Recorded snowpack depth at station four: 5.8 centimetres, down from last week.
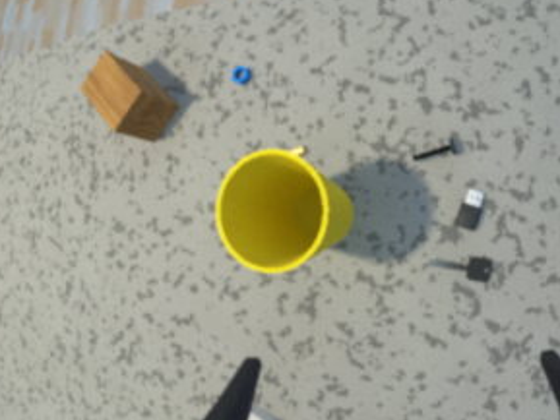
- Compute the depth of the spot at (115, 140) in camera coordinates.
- 50 centimetres
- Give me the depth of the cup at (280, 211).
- 38.2 centimetres
